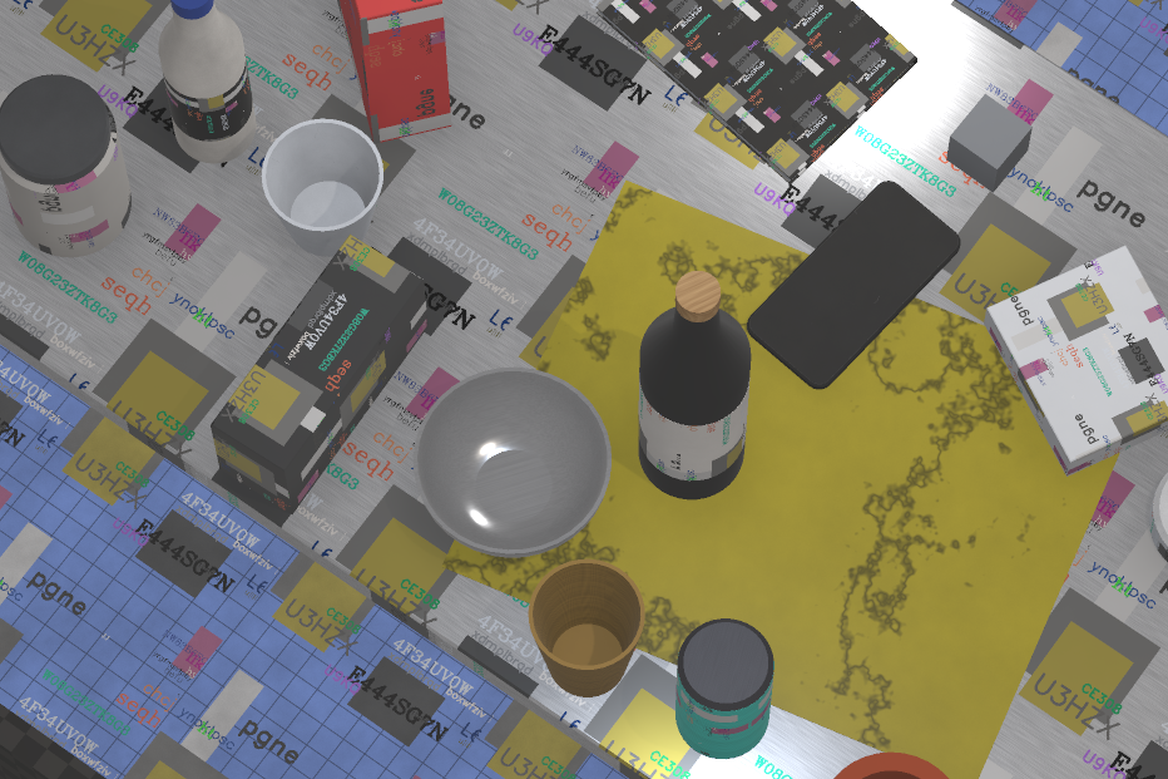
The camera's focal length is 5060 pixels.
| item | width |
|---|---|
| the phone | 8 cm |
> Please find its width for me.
8 cm
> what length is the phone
17 cm
